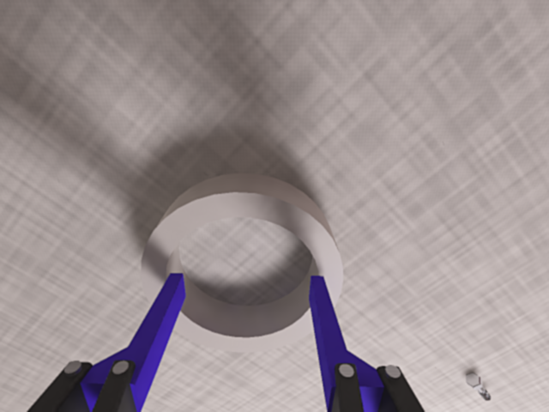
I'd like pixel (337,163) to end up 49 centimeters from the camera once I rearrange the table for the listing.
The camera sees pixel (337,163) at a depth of 15 centimeters.
